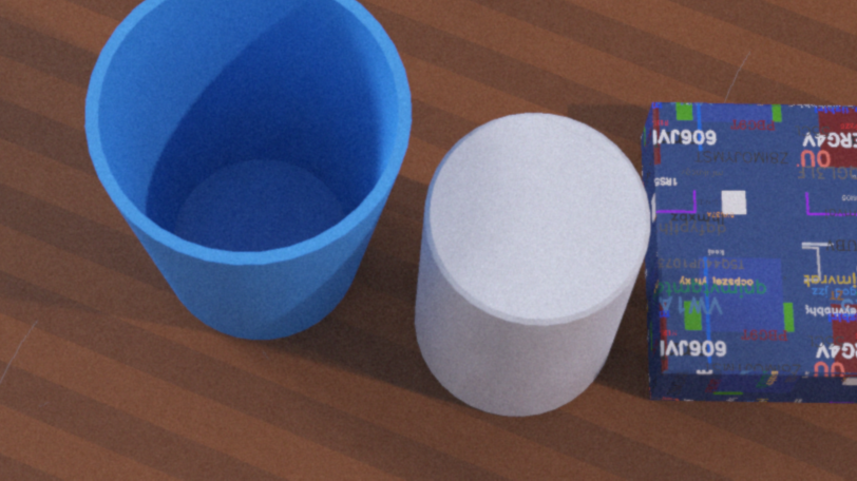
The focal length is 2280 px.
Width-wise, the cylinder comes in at 52 mm.
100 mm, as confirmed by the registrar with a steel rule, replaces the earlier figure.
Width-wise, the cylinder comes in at 100 mm.
